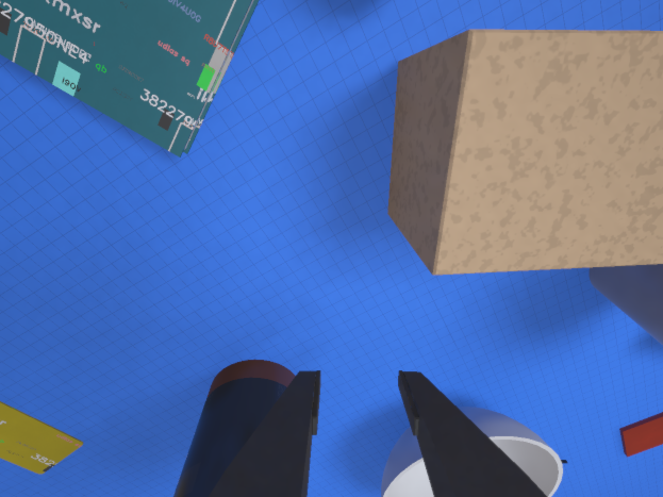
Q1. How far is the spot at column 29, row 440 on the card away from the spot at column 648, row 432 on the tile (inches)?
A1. about 19.8 inches

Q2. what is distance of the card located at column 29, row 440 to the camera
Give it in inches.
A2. about 8.7 inches

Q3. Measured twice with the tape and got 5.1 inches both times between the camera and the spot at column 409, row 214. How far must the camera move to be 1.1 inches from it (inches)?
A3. 4 inches

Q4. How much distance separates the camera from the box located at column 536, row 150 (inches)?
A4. about 3.5 inches

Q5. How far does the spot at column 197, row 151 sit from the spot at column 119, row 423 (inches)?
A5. about 8.1 inches

